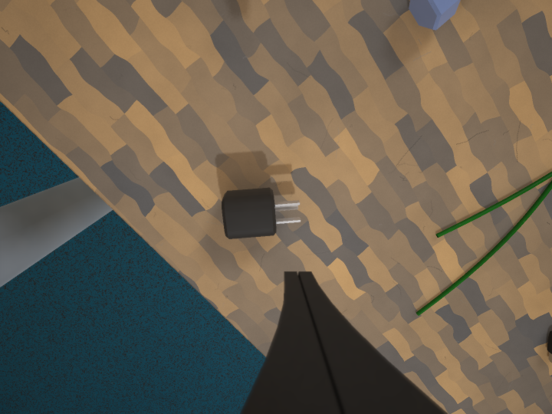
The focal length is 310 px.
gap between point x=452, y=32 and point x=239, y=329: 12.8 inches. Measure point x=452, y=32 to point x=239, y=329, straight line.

12.8 inches

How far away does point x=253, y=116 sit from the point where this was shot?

about 10 inches

